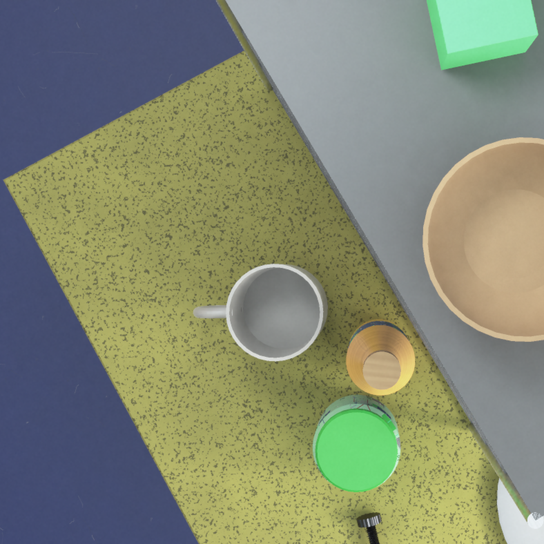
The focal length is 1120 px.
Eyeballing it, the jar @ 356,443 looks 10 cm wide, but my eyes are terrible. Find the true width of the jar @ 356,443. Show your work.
Depth ≈ 101.1 cm
Opposite edges: (313, 443), (400, 443)
Apparent span = 400 − 313 = 87 px
Physical span = depth × apparent span ÷ focal length = 101.1 × 87 ÷ 1120 = 7.9 cm
